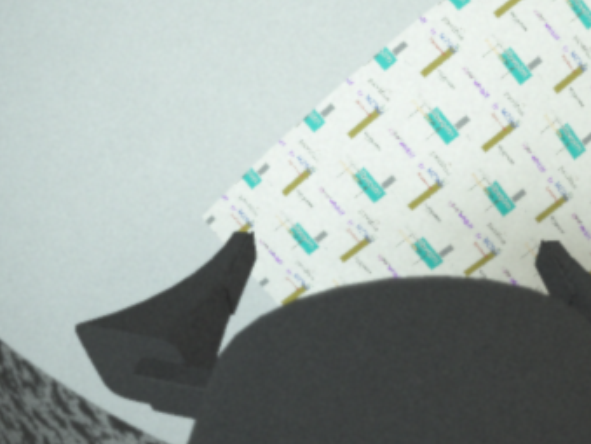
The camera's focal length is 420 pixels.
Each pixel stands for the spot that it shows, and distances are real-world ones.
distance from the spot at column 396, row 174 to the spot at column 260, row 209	3.6 inches
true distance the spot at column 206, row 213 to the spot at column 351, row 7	6.5 inches
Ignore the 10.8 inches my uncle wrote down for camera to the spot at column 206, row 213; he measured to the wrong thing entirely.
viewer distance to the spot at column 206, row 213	11.3 inches
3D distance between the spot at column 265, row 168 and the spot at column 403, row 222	3.7 inches
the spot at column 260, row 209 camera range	10.8 inches
